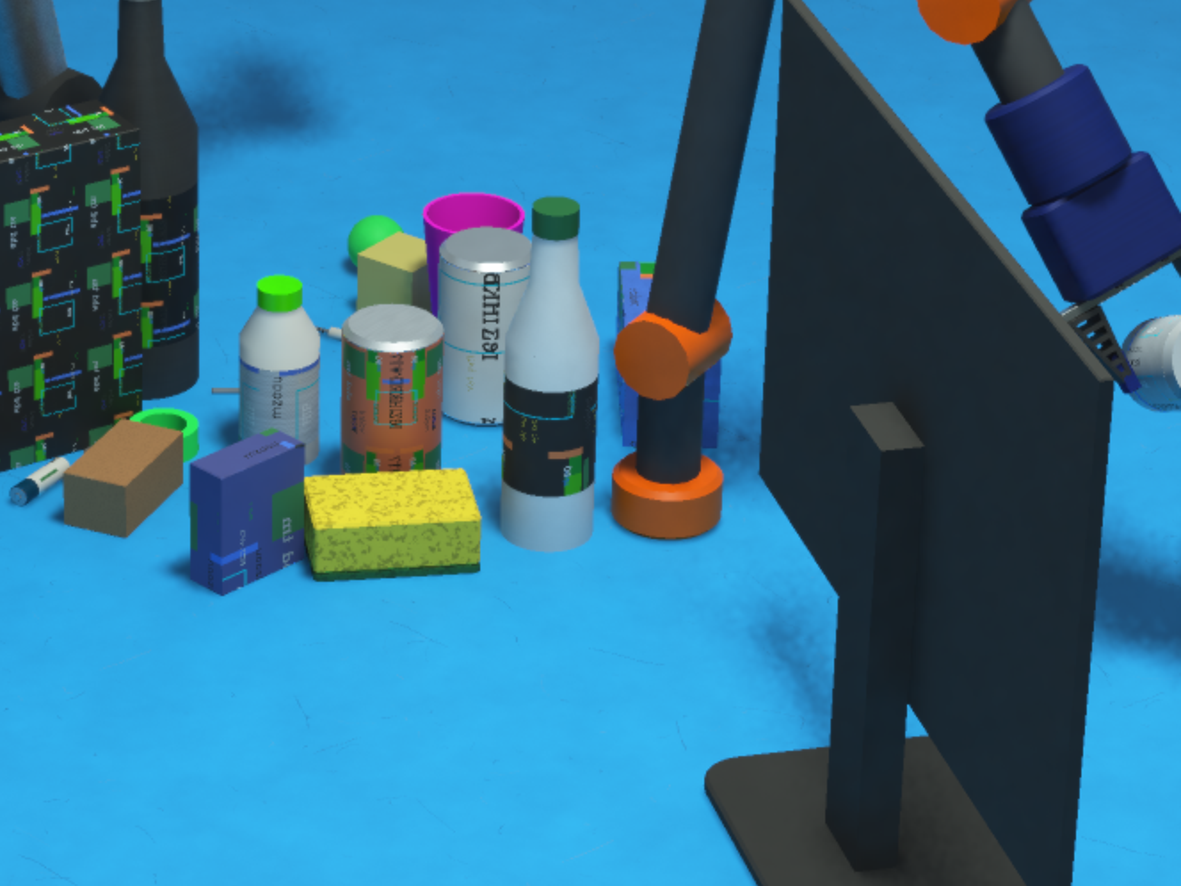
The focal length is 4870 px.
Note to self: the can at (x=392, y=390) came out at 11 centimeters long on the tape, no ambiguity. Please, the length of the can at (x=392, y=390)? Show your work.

Actual size = 11.0 cm (given)
No estimate is needed, so the answer is 11.0 cm.
